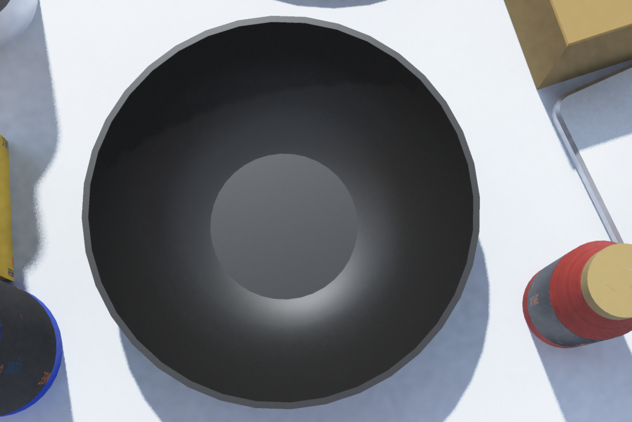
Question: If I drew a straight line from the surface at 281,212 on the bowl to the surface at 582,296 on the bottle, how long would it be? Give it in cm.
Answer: About 17cm.

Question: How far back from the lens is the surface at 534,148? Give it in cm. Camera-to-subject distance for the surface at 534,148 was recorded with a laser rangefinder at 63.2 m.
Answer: 63.2 m can't be right. It looks like about 63.2cm.

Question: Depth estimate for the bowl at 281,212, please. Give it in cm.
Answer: About 62.3cm.

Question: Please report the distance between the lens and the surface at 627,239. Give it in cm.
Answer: About 61.3cm.

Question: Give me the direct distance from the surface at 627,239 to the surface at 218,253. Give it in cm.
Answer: About 20.2cm.

